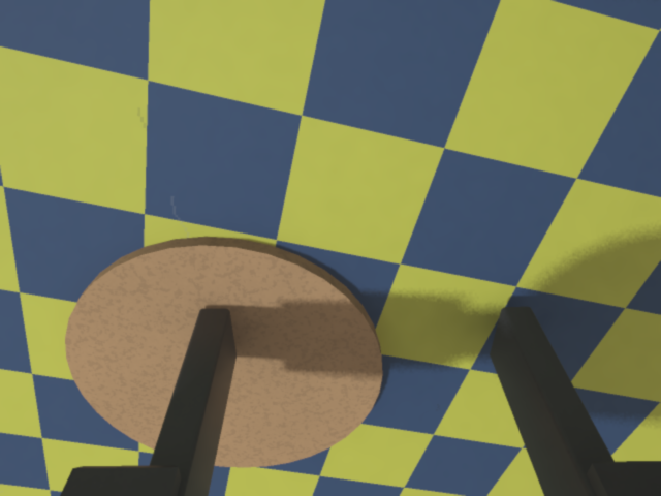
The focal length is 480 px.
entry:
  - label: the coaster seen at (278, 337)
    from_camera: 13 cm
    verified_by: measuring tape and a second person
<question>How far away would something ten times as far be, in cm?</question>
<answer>130 cm</answer>
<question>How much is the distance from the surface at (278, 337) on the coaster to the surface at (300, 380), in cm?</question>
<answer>approximately 1.8 cm</answer>
